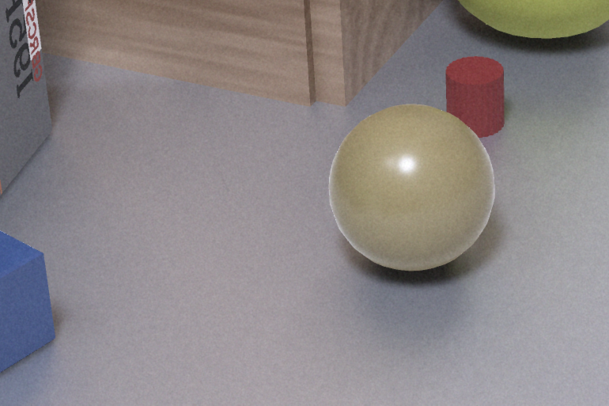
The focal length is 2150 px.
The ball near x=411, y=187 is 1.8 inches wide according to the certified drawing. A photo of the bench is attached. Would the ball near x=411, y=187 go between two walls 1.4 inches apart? No
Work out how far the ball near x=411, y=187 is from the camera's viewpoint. About 23 inches
